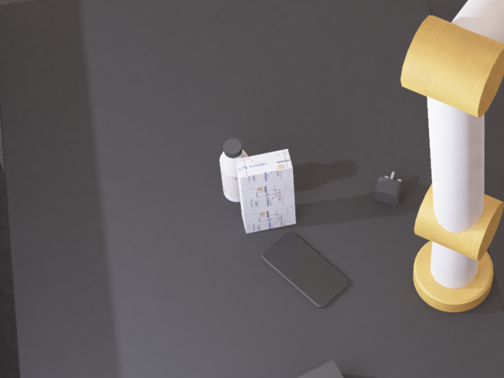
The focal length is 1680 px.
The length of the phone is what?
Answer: 0.14 meters
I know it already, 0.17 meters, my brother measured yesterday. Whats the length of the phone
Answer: 0.17 meters
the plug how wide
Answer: 0.05 meters
